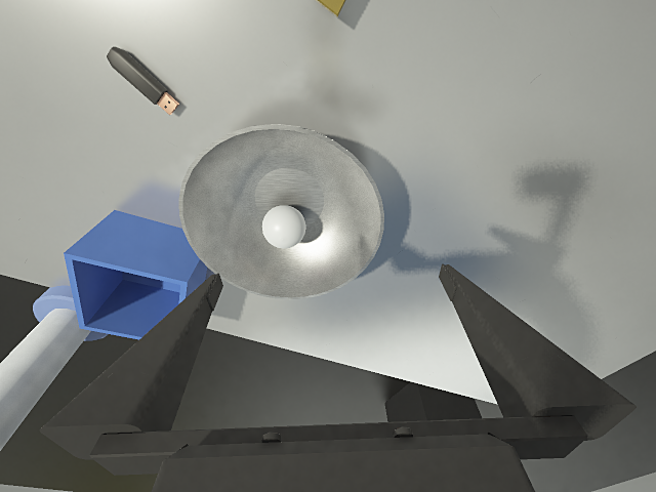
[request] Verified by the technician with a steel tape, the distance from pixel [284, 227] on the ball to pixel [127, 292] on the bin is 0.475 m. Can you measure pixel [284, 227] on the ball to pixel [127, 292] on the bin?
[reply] 0.475 m
